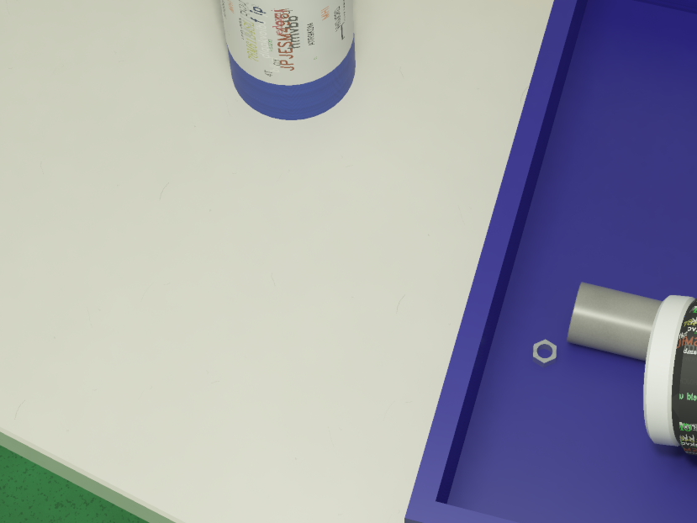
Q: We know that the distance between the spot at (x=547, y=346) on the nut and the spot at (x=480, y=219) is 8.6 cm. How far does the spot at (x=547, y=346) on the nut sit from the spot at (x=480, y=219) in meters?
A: 0.086 m
